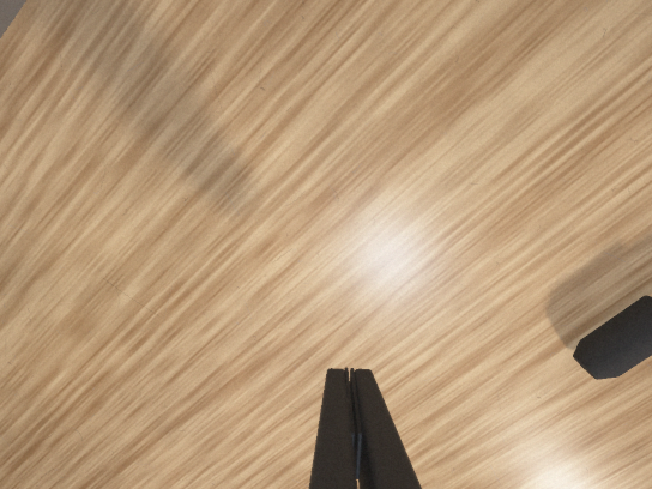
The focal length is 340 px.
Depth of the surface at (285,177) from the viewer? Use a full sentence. The camera sees the surface at (285,177) at a depth of 0.15 m.
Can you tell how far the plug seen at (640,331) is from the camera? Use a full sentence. The distance from the camera to the plug seen at (640,331) is 0.137 m.
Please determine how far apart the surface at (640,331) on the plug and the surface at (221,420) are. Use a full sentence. The straight-line distance between the surface at (640,331) on the plug and the surface at (221,420) is 0.197 m.
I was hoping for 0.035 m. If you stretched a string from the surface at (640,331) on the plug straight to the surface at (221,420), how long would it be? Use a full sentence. Between the surface at (640,331) on the plug and the surface at (221,420), the distance is 0.197 m.
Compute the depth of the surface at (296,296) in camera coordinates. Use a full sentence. Relative to the camera, the surface at (296,296) sits at a depth of 0.161 m.
